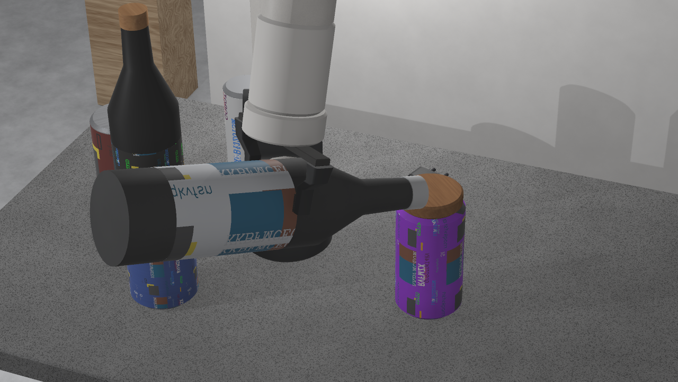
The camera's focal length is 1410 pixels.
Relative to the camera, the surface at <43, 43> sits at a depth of 3.44 m.
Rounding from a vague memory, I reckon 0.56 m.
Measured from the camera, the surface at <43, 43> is 3.44 m away.
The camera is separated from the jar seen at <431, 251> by 1.44 m.
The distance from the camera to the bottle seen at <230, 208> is 1.12 m.
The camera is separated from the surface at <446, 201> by 1.42 m.
